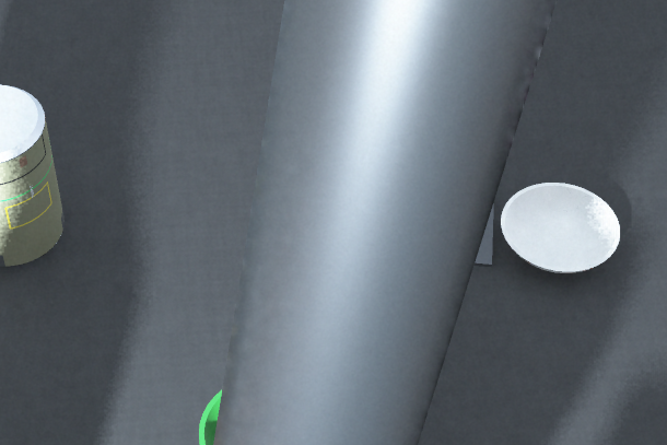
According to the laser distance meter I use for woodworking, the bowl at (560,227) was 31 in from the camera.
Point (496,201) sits 32 in from the camera.
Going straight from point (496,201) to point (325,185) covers 19 in.
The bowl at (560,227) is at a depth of 31 in.
